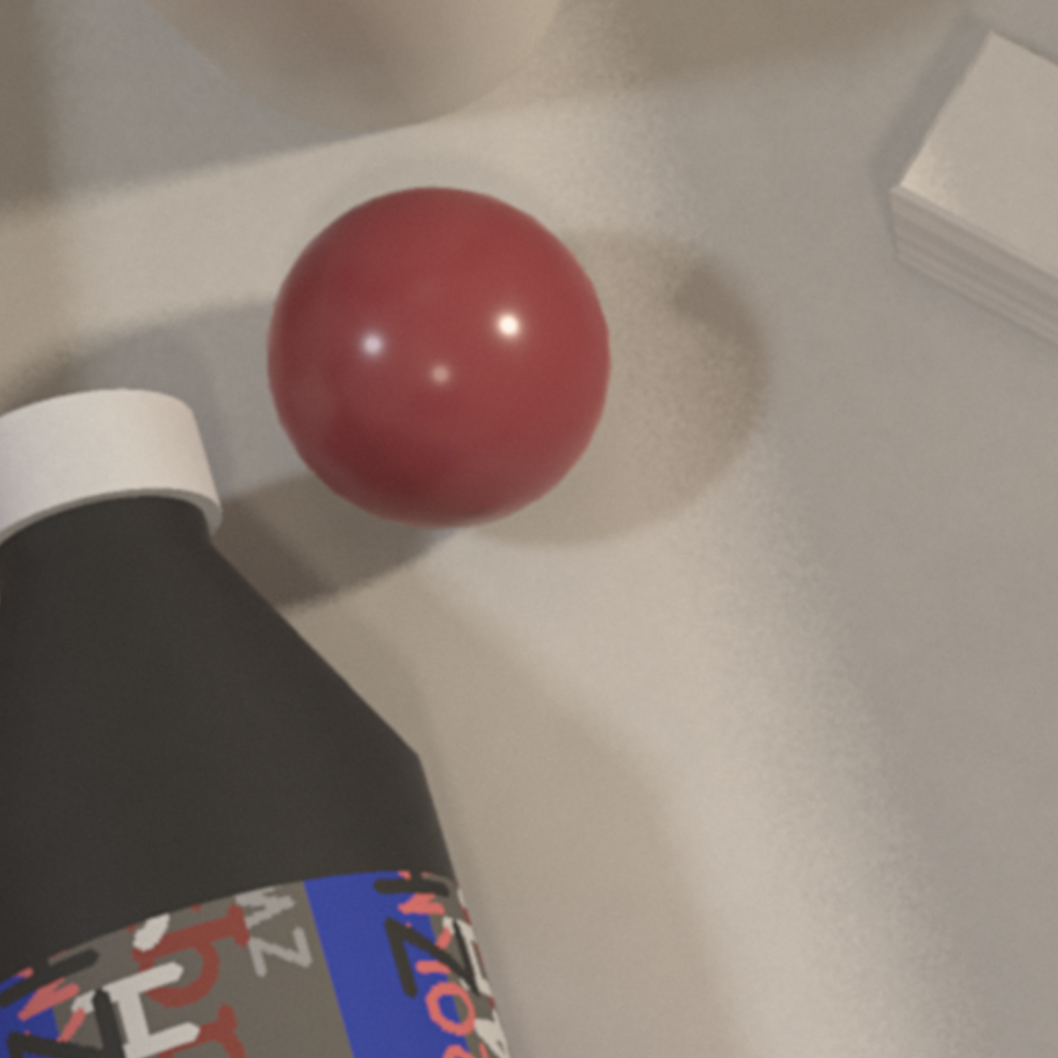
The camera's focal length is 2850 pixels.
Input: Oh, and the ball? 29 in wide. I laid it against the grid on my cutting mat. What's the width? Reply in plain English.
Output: About 1.6 in, going by the photo. Is 29 in a typo?
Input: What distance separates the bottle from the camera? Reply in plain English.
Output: I'd estimate 11.9 in.
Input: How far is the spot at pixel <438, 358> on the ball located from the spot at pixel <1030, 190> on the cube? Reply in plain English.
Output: About 3 in, straight-line.
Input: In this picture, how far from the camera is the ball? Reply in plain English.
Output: Somewhere near 13.3 in.
